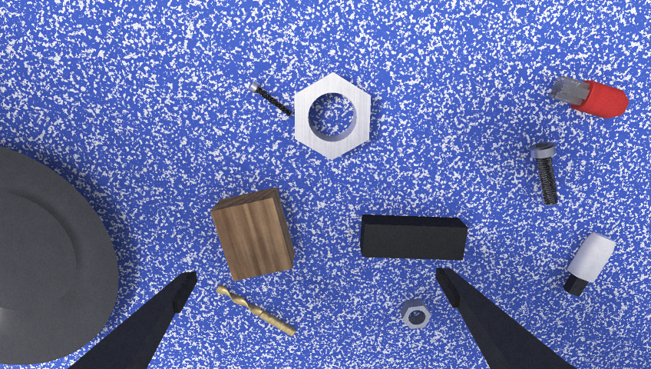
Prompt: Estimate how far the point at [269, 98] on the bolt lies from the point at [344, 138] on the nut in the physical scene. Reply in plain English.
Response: Taking depth into account, the point at [344, 138] on the nut and the point at [269, 98] on the bolt are 1.9 inches apart.

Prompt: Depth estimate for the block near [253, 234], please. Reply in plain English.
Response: The z-distance from the camera to the block near [253, 234] is 8.3 inches.

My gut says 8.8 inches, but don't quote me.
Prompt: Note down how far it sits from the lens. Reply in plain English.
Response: The block near [253, 234] is at a depth of 8.3 inches.

